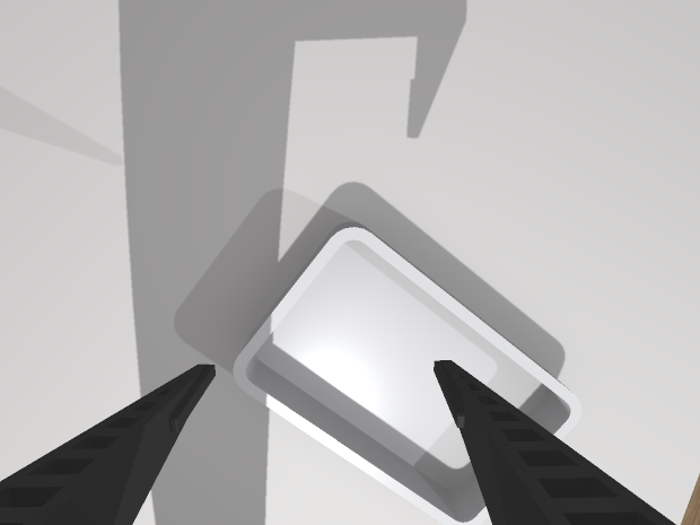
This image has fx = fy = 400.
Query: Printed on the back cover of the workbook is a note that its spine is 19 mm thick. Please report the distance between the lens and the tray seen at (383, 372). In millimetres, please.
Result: 263 mm
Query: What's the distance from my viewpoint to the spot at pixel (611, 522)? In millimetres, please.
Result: 65 mm
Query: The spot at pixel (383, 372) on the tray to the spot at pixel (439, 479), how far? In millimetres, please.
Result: 93 mm
